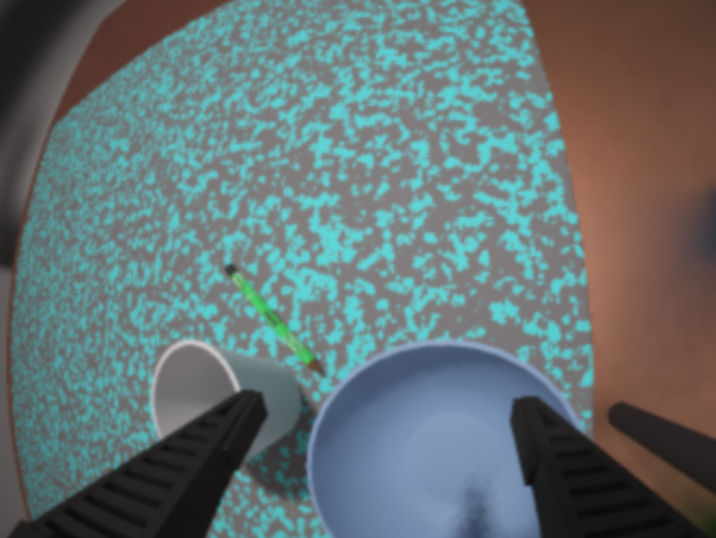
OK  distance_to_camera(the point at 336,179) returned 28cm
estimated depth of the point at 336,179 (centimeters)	28
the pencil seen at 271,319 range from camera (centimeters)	26
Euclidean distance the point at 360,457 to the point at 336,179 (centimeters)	20
